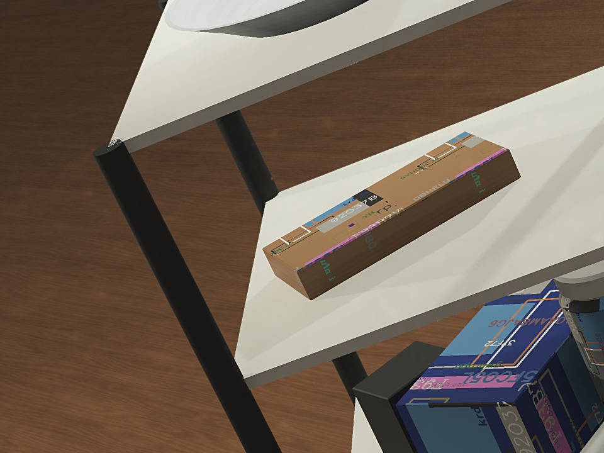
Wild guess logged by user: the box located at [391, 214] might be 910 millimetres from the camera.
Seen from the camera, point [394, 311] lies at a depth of 1107 millimetres.
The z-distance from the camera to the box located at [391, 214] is 1178 millimetres.
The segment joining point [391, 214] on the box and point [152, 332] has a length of 1366 millimetres.
